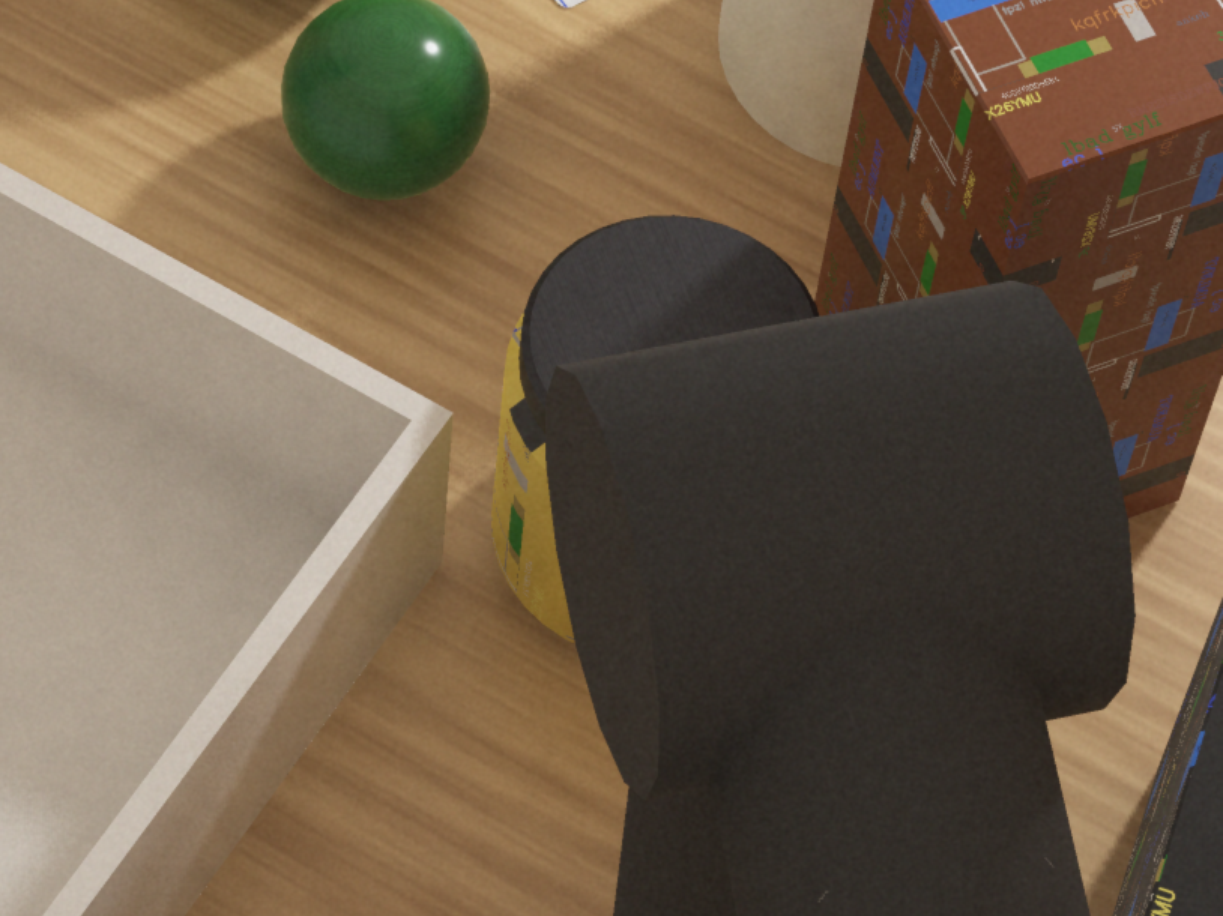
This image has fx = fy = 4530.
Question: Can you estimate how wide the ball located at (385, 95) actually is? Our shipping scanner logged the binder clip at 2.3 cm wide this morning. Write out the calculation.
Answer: Distance ~ 121.3 cm
Edges: (311, 168), (459, 21)
Size in pixels = sqrt((459 - 311)**2 + (168 - 21)**2) = 209 px
Real size = distance * size in pixels / focal length = 121.3 * 209 / 4530 = 5.6 cm
